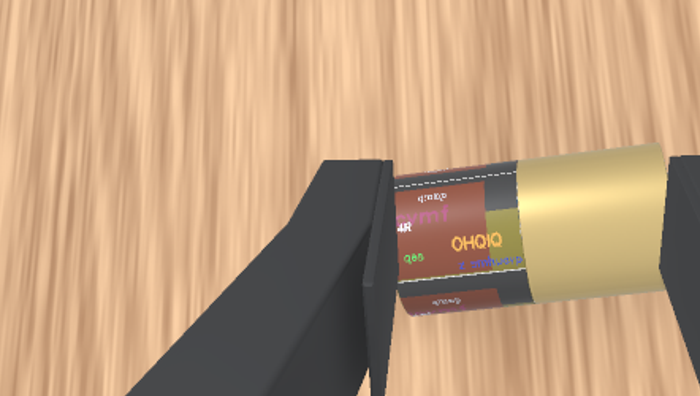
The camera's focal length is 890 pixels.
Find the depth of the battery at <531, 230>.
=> 0.186 meters
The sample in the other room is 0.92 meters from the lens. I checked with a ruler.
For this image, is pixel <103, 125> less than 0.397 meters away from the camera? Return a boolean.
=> True
